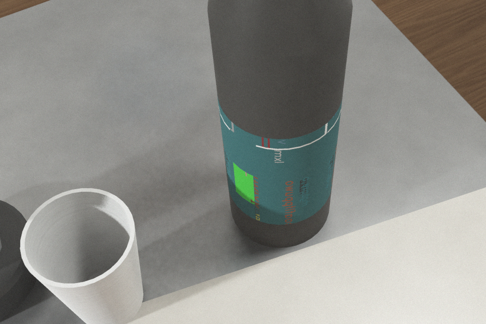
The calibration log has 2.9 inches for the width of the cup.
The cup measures 2.9 inches across.
